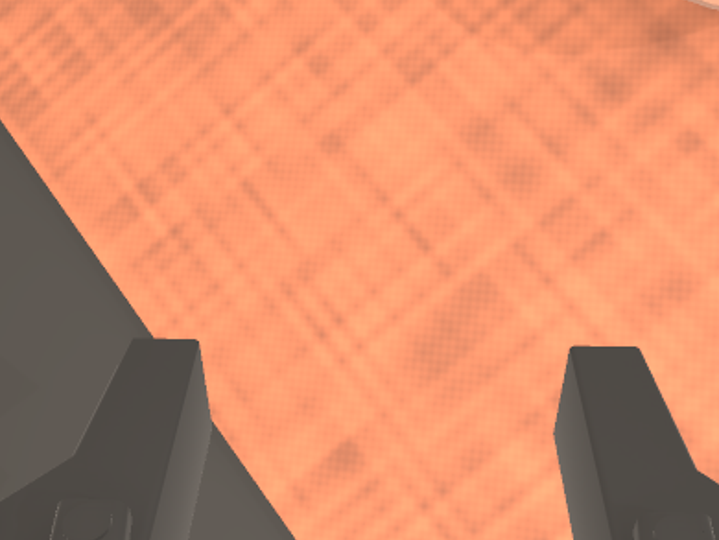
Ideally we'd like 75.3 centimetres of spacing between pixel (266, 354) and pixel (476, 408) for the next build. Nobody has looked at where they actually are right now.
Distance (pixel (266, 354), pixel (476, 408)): 4.9 centimetres
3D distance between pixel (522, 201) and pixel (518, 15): 4.4 centimetres
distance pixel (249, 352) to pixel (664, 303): 9.1 centimetres
